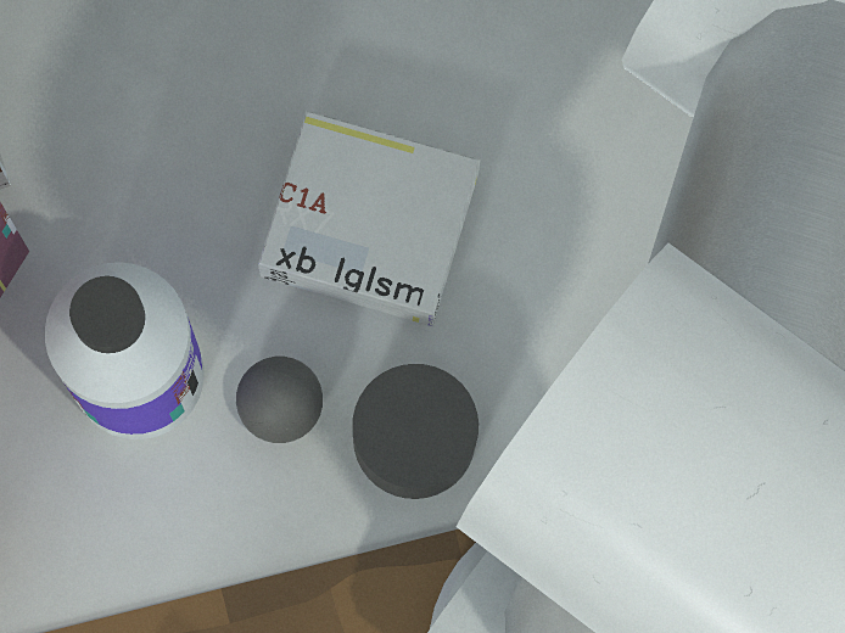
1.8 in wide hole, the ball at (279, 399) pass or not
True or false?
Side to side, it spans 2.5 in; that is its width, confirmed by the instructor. False
